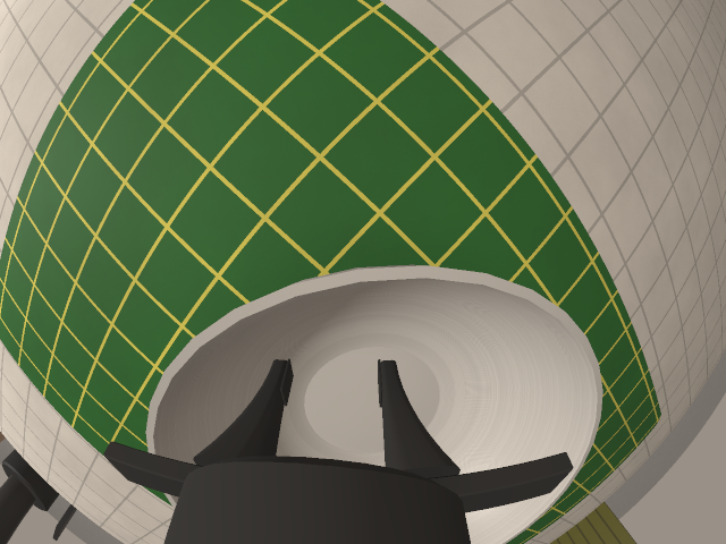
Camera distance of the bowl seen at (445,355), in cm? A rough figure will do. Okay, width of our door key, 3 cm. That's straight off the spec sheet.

15 cm

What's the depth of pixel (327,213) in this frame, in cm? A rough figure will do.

14 cm

